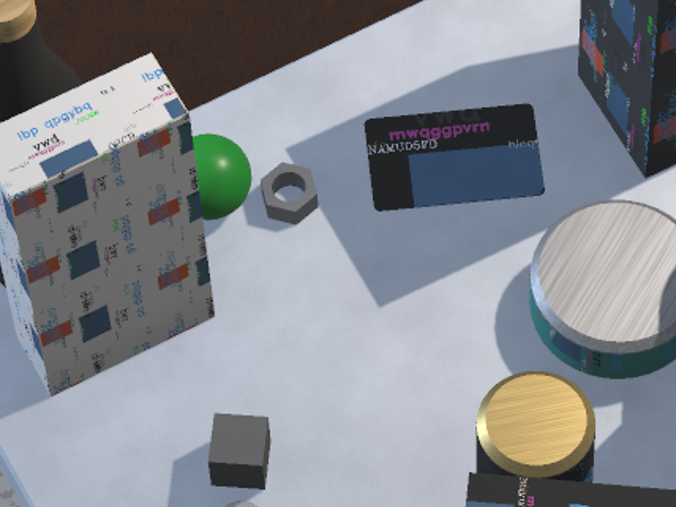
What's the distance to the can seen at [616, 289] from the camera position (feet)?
6 ft or so.

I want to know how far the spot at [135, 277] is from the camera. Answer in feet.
I'd say 6 ft.

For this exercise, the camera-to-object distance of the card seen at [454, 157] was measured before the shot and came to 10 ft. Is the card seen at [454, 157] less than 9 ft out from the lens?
No.

